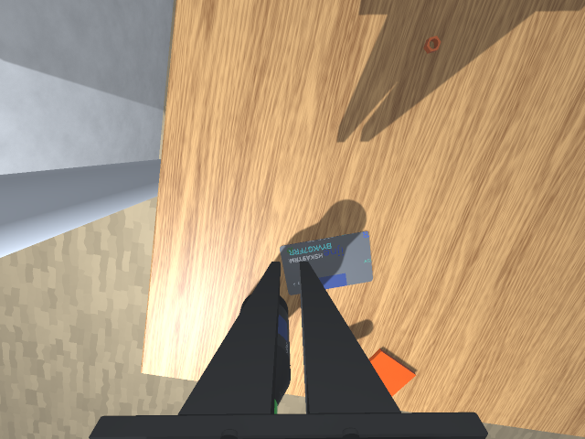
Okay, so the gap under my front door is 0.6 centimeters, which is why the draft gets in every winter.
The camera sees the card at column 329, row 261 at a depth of 24.5 centimeters.
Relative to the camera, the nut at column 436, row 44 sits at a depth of 19.6 centimeters.
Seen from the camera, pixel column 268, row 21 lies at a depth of 19 centimeters.
